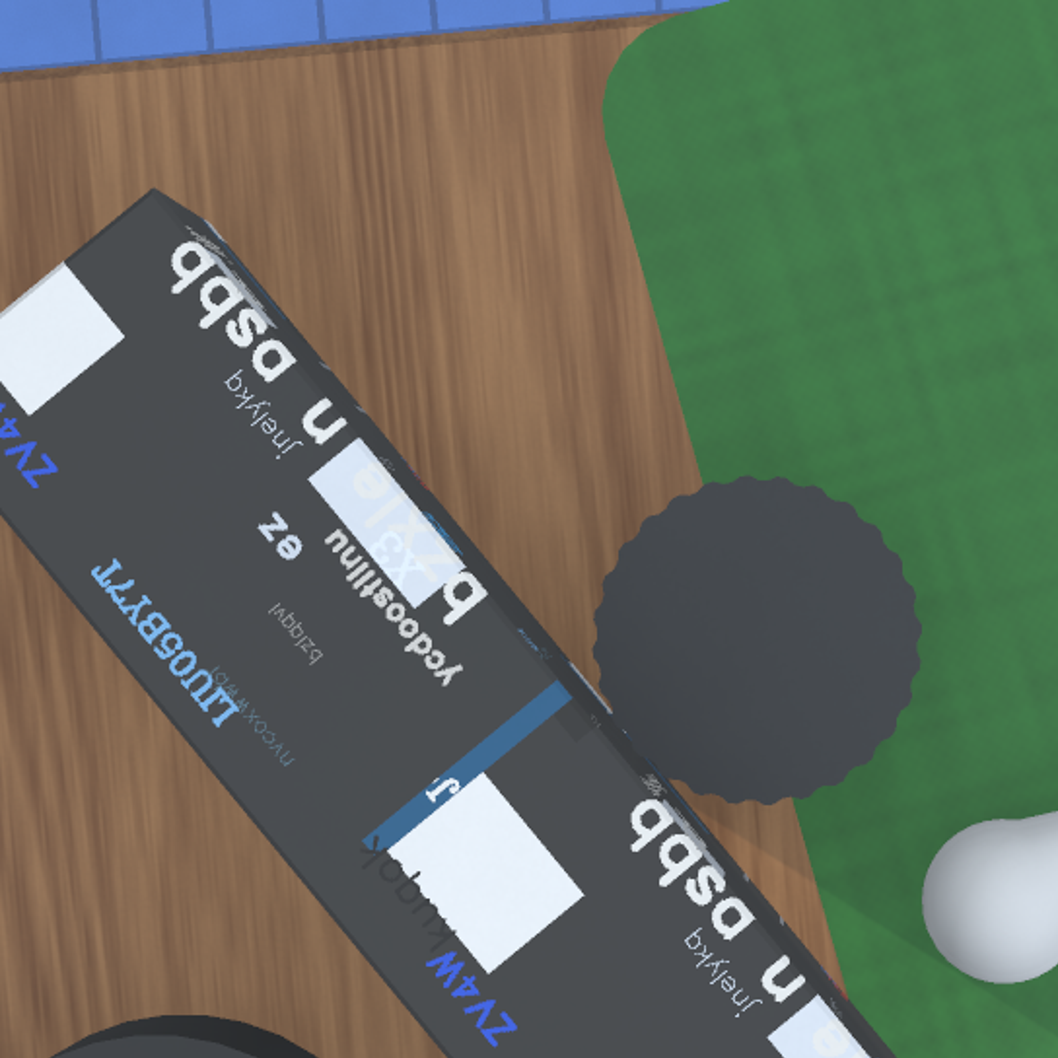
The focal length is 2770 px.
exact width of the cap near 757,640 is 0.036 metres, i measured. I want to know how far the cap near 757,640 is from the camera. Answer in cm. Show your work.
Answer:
Real size ≈ 3.6 cm (your figure)
Endpoints: (596, 640), (916, 640)
Size in pixels = 916 - 596 = 320 px
Depth = focal length * real size / size in pixels = 2770 * 3.6 / 320 = 31.2 cm
